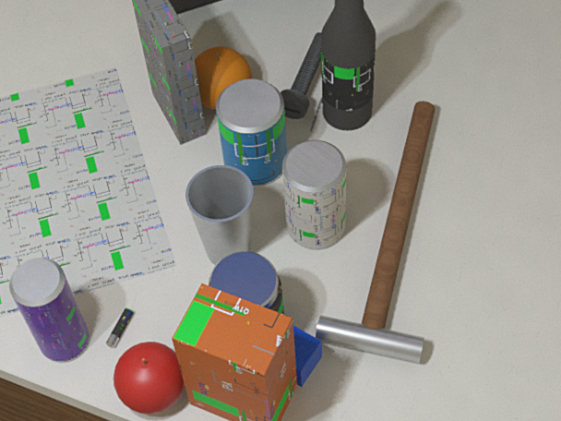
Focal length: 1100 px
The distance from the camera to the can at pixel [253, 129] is 1177 mm.
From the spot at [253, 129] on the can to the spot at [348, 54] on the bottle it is 131 mm.
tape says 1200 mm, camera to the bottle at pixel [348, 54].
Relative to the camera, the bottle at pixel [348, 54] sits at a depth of 1200 mm.
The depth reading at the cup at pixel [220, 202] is 1204 mm.
